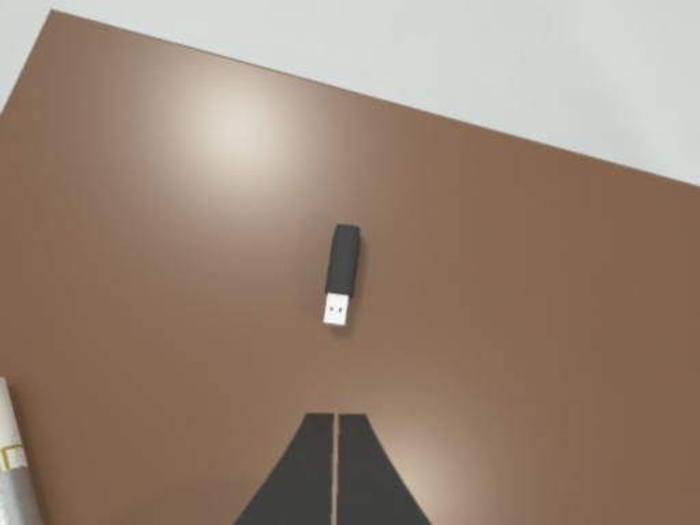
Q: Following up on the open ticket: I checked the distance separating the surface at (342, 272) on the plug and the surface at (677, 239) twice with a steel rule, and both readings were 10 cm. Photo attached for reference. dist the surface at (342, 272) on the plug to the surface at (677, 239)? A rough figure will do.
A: That's given as 10 cm.
